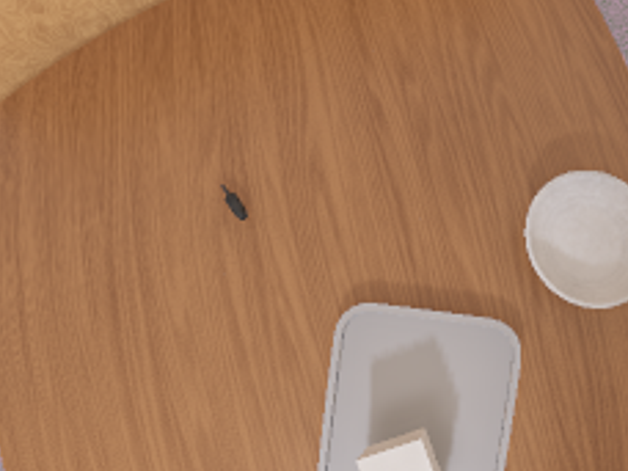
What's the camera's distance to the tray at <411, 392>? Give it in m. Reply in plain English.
I'd estimate 0.32 m.
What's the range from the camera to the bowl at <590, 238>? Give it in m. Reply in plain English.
The bowl at <590, 238> sits about 0.308 m away.
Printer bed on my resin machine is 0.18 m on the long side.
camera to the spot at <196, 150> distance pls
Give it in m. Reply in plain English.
Looks like 0.42 m.
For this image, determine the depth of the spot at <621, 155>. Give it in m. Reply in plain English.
It's roughly 0.319 m from the lens.
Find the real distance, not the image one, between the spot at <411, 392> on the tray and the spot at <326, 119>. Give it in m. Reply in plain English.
It comes to 0.226 m.
